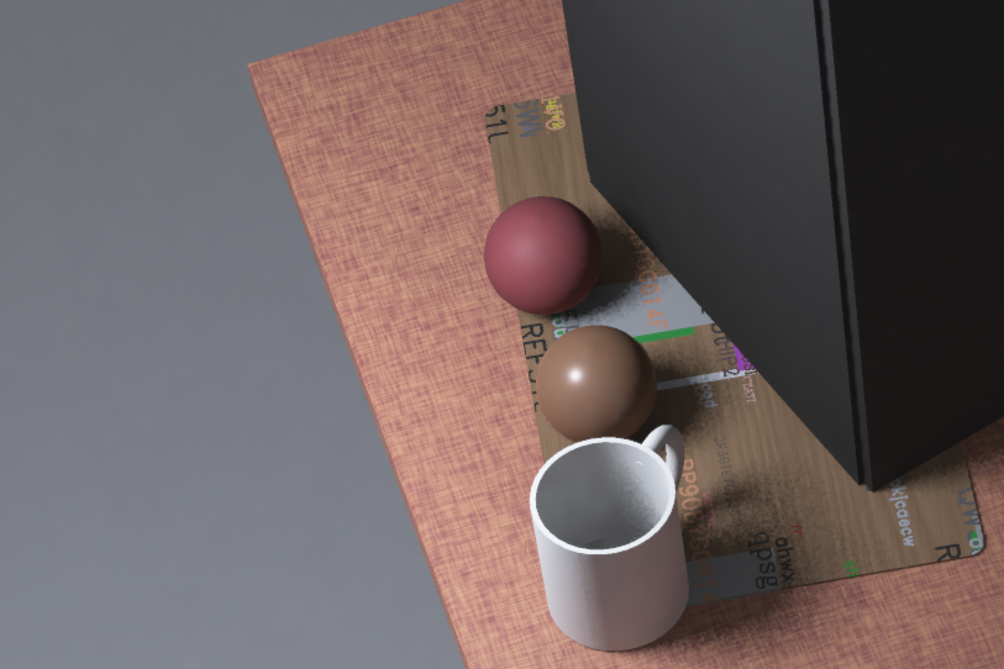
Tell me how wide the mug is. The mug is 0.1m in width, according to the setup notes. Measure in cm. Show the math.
Physical size = 10.0 cm (from the question)
No estimate is needed, so the answer is 10.0 cm.
